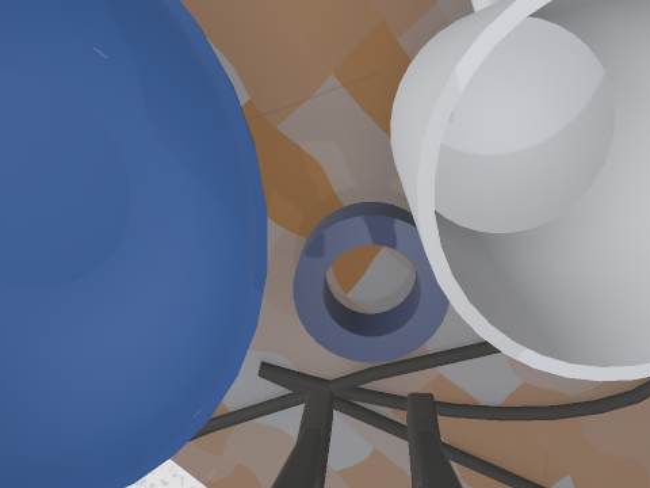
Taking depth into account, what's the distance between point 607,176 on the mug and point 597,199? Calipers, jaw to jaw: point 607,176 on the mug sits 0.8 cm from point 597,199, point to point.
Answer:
0.8 cm.
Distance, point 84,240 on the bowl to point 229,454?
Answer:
~9 cm.
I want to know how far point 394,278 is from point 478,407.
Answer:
~5.5 cm.
